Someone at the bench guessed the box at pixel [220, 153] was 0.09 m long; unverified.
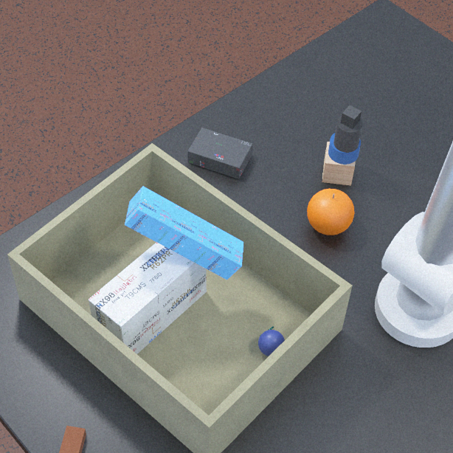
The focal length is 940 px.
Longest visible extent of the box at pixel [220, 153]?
0.1 m
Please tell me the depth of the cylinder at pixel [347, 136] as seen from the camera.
1.52 m
